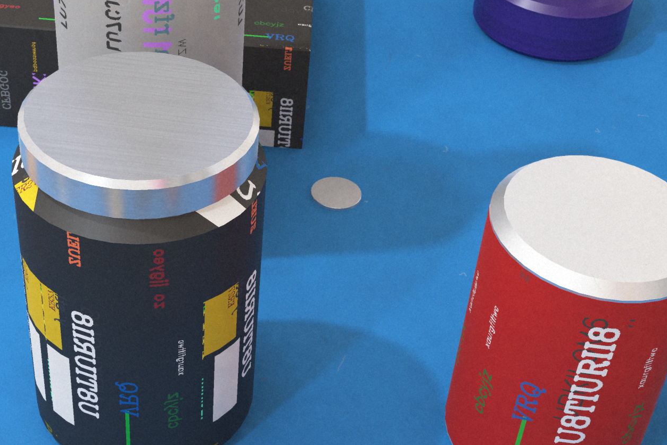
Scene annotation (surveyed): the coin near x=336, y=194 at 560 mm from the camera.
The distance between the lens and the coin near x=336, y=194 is 560 mm.
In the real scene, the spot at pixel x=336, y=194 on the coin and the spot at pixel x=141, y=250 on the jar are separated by 217 mm, point to point.
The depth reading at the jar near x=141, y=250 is 352 mm.
